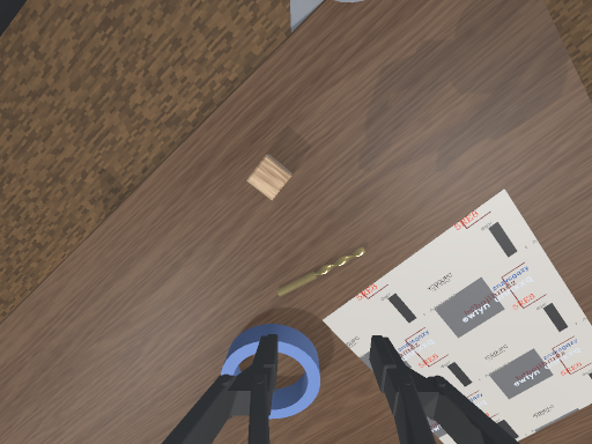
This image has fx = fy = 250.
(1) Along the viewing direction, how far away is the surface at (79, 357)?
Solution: 0.273 metres, roughly.
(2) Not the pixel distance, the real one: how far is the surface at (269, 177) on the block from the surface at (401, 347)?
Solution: That's roughly 0.23 metres.
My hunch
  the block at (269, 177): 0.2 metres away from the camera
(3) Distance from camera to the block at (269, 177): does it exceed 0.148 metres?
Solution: Yep
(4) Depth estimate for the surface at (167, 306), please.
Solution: About 0.255 metres from the camera.
